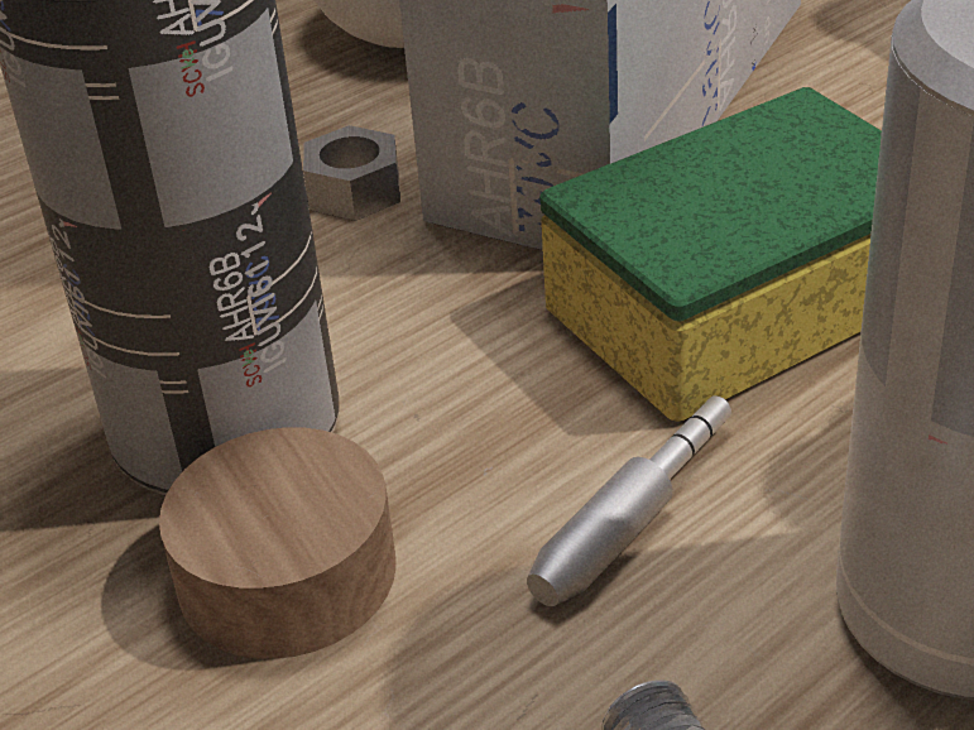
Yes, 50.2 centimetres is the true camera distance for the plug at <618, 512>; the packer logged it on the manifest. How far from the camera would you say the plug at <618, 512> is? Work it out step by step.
Distance from the camera = 50.2 cm (from the question)
Answer: 50.2 cm
